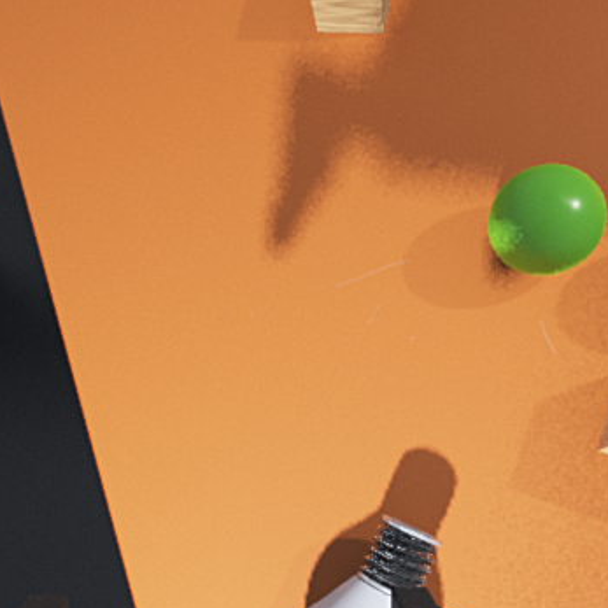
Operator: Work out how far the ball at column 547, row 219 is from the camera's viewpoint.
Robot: Approx. 25.9 cm.
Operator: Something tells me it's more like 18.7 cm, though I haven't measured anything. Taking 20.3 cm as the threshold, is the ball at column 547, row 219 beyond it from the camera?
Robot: Yes.
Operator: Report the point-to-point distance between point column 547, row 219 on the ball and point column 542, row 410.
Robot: Approx. 8.1 cm.
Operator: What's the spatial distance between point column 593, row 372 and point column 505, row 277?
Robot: Approx. 5.5 cm.
